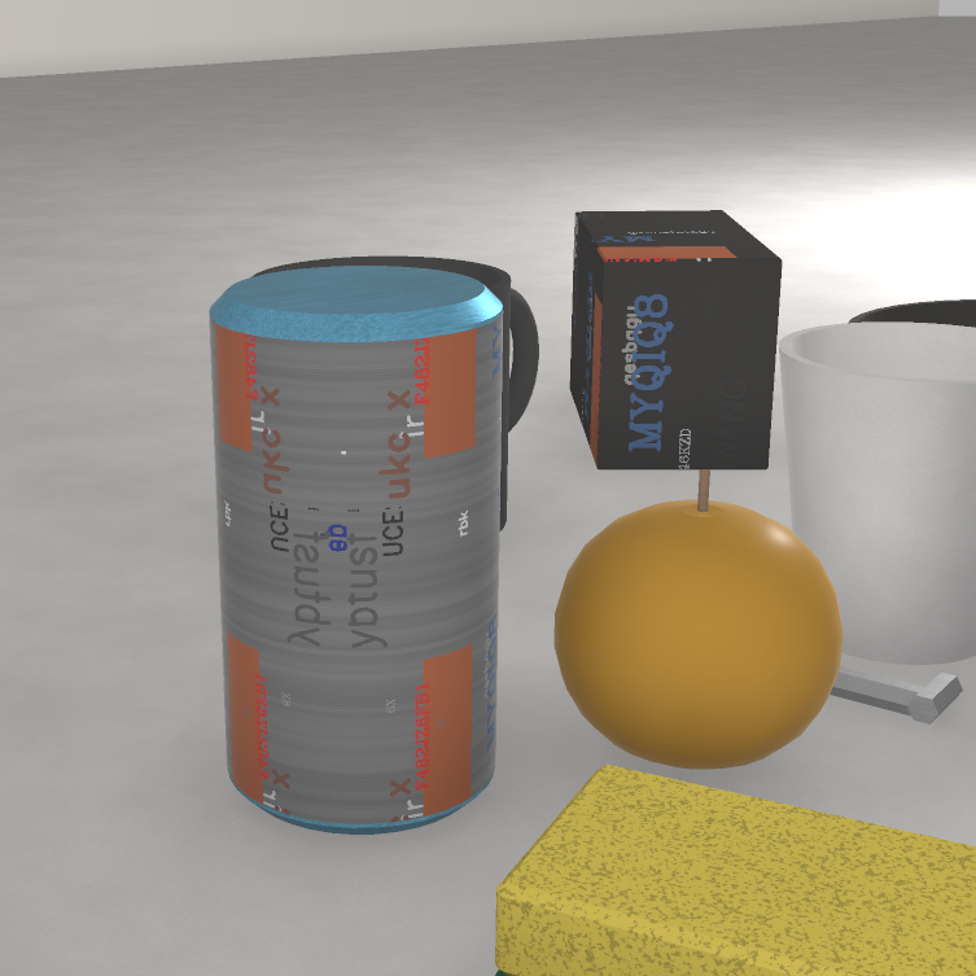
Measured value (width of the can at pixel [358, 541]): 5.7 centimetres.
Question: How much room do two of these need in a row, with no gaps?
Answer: 11.4 centimetres

